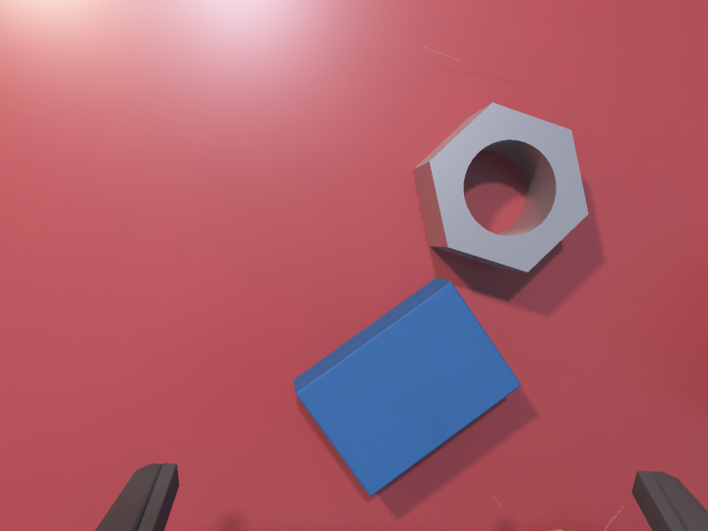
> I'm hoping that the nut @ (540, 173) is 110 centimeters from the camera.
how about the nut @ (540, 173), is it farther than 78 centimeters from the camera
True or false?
false
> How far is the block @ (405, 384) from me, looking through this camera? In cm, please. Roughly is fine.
17 centimeters
